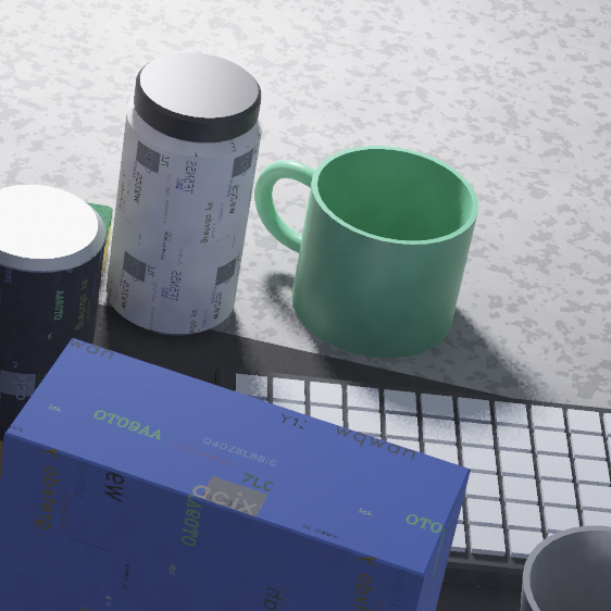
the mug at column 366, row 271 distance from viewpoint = 119.9 cm
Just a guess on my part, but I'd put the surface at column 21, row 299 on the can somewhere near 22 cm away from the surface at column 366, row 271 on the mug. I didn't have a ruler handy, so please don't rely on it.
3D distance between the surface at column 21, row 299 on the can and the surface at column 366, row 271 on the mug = 21.2 cm
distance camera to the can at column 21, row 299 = 106.3 cm
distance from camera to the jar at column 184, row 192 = 115.7 cm
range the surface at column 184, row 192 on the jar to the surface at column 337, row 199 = 13.1 cm
